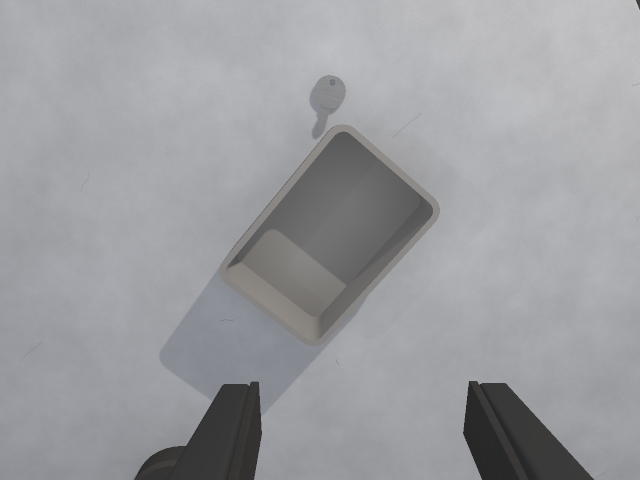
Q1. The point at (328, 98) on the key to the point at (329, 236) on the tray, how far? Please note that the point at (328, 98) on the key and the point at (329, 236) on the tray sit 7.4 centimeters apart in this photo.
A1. 7.4 centimeters, as you mentioned.

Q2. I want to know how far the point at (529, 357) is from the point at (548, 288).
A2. Straight line: 4.5 centimeters.

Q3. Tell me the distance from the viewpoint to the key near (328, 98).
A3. The depth is 23.6 centimeters.

